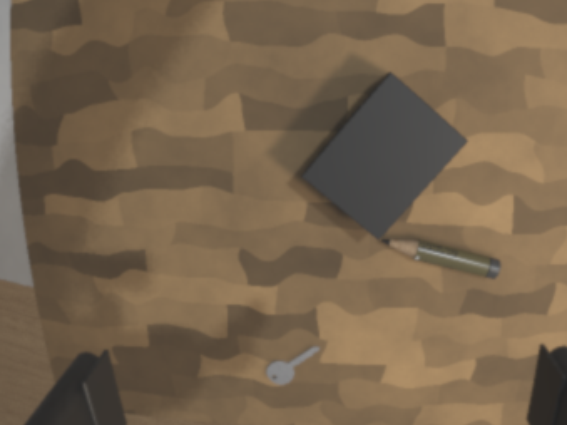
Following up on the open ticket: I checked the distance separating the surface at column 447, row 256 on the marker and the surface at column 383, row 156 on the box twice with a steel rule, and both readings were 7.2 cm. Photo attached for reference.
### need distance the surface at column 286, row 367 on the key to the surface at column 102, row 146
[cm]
18 centimetres.

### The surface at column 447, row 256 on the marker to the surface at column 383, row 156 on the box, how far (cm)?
7.2 centimetres.

